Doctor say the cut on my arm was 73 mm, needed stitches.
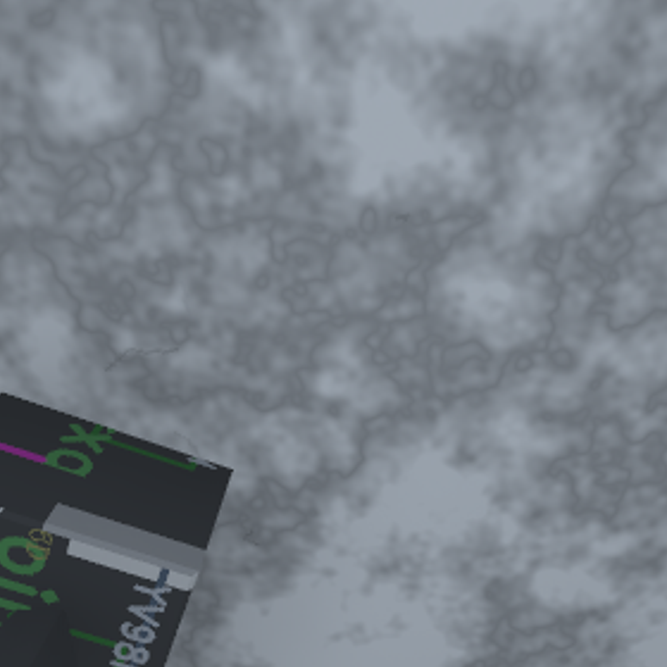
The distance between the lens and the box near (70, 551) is 117 mm.
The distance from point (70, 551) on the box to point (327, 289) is 57 mm.
